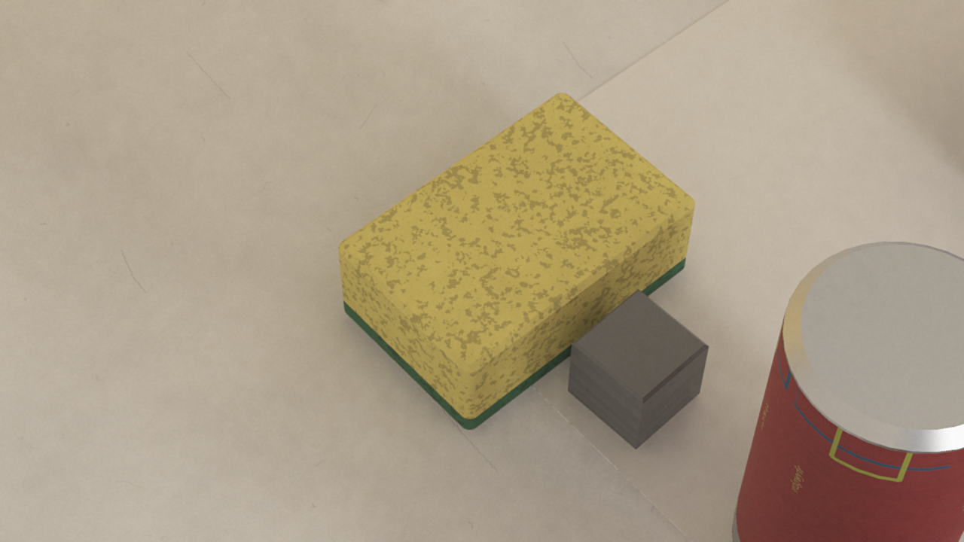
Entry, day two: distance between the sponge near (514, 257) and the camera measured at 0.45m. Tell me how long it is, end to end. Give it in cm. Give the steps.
Depth ~ 45.0 cm (given)
Edges: (386, 352), (642, 156)
Size in pixels = sqrt((642 - 386)**2 + (352 - 156)**2) = 322 px
Focal length ~ 1820 px
Real size = depth * size in pixels / focal length = 45.0 * 322 / 1820 = 8.0 cm
